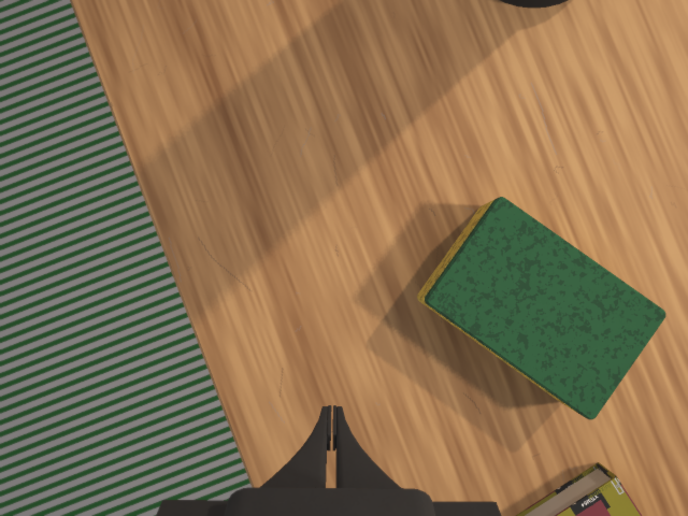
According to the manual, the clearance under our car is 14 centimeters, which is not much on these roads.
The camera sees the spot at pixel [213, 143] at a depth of 24.5 centimeters.
